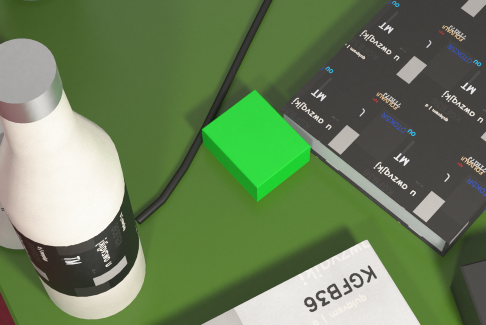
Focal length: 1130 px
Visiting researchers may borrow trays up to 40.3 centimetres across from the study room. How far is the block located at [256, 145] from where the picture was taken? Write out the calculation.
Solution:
True size: about 5.5 cm
Opposite edges: (225, 111), (287, 177)
Size in pixels = sqrt((287 - 225)^2 + (177 - 111)^2) = 91 px
Depth = focal length * true size / size in pixels = 1130 * 5.5 / 91 = 68.3 cm
